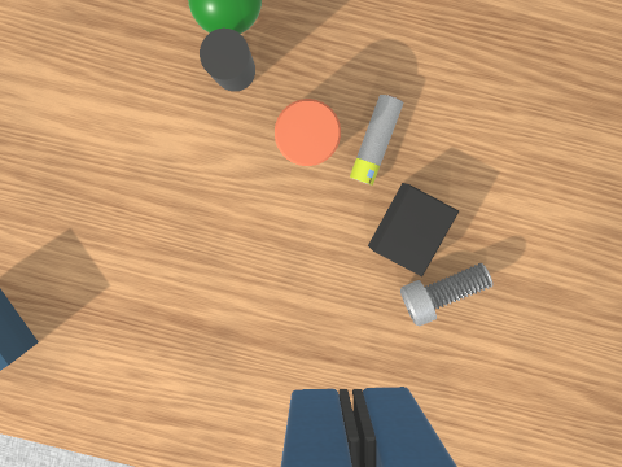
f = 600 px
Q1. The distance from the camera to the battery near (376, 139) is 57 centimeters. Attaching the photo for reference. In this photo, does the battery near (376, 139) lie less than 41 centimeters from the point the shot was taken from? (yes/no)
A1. no

